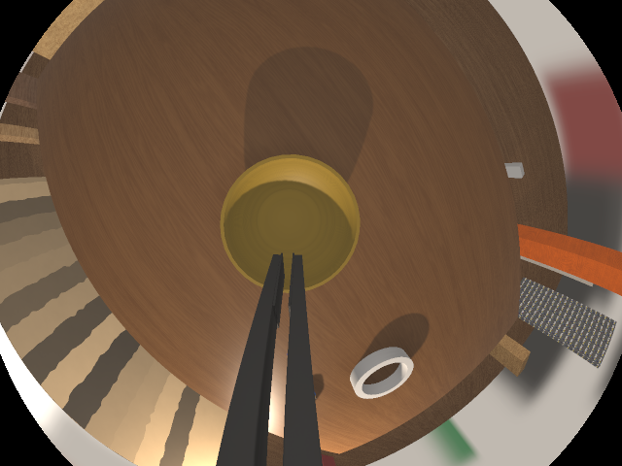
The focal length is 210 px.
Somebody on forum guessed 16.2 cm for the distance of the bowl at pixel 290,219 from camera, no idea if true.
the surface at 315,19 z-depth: 15.6 cm.
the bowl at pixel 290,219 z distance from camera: 19.6 cm.
